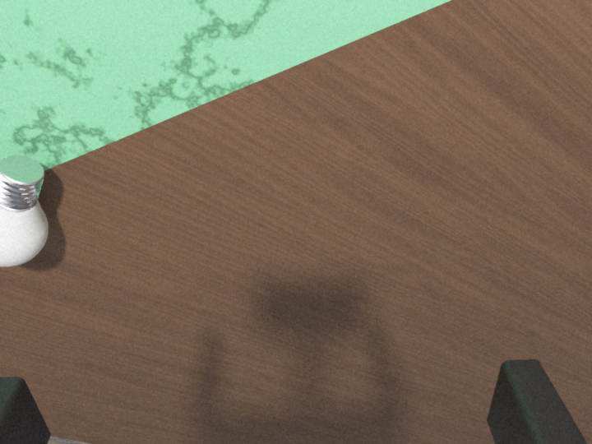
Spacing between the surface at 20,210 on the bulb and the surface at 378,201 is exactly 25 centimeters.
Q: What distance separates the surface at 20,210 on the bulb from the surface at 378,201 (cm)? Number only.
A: 25
